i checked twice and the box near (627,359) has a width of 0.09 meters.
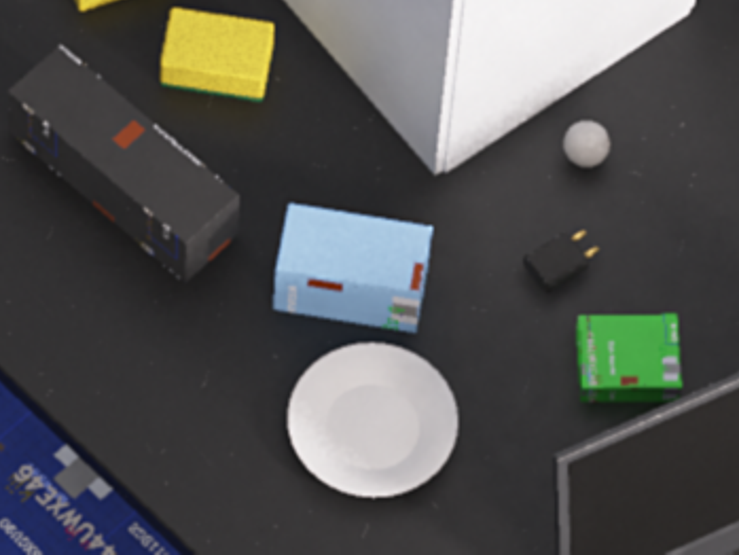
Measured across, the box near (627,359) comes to 0.09 meters.
